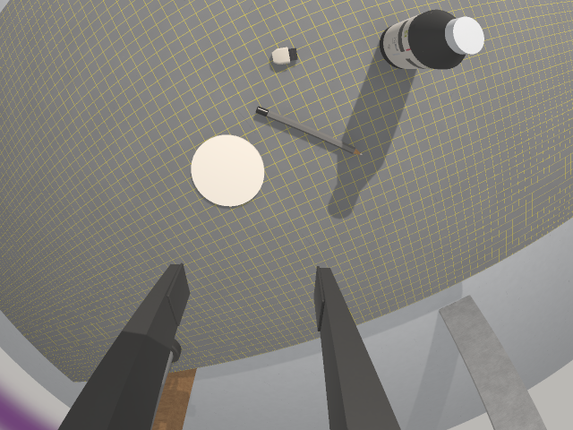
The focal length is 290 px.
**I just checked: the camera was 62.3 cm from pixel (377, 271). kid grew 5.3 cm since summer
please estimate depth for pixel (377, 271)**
62.3 cm

